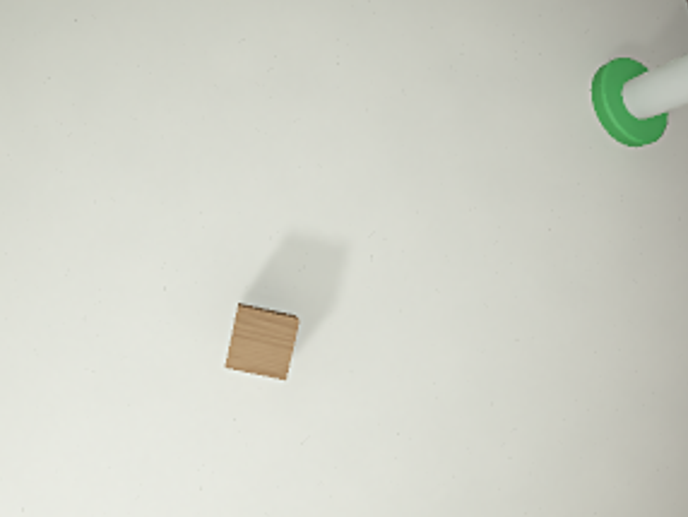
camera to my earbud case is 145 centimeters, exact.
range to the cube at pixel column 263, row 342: 39 centimeters
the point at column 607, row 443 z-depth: 49 centimeters
